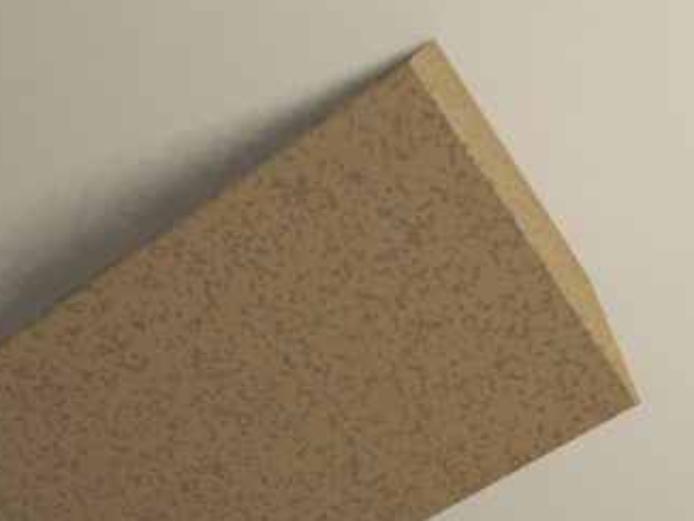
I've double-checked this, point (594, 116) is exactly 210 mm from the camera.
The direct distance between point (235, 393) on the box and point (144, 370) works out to 21 mm.
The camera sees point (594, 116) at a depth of 210 mm.
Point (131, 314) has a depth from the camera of 165 mm.
